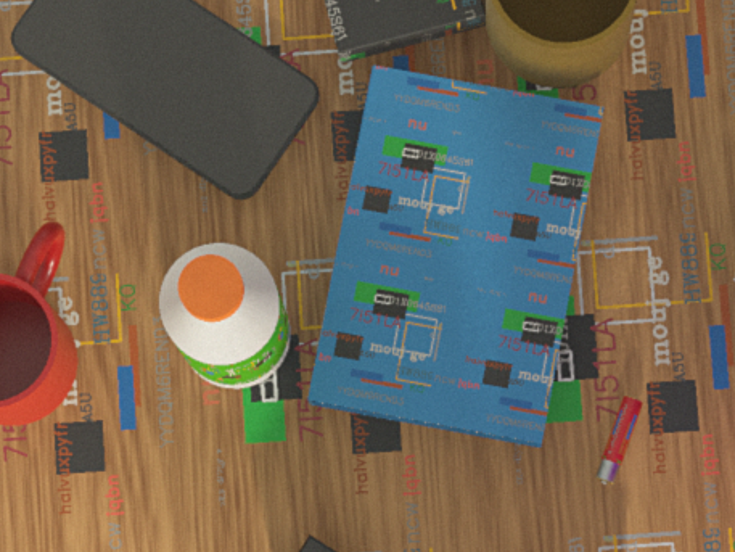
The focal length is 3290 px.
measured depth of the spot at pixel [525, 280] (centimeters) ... 166
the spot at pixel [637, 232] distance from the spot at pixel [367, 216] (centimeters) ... 14
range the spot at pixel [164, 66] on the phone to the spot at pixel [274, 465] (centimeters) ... 21
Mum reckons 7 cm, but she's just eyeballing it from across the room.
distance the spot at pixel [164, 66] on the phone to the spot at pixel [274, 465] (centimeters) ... 21
